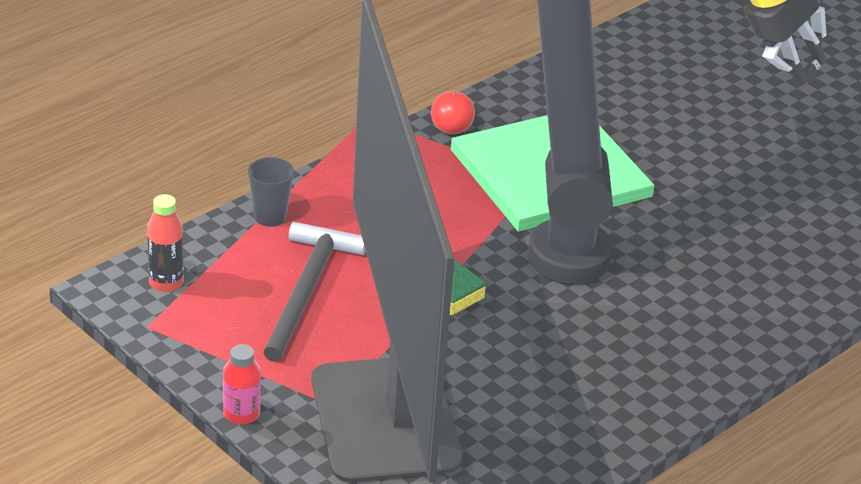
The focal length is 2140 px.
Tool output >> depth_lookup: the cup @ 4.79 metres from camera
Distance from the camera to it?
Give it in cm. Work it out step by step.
Depth = 479.0 cm (from the question)
So the depth is 479.0 cm.
